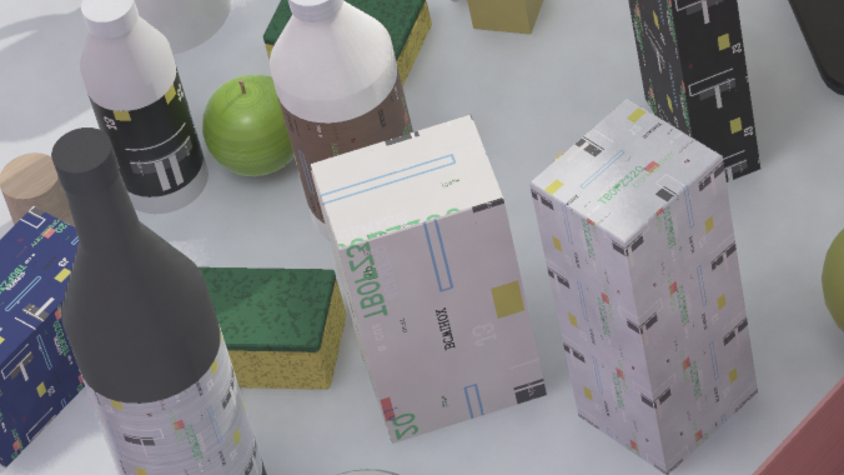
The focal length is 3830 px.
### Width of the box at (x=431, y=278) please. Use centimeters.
9 centimetres

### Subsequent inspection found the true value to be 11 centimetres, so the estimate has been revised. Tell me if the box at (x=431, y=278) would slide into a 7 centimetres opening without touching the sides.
no

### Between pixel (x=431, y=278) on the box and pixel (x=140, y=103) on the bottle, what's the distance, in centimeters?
30 centimetres

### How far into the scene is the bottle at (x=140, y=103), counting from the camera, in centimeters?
260 centimetres

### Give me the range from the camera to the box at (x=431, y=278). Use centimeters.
242 centimetres

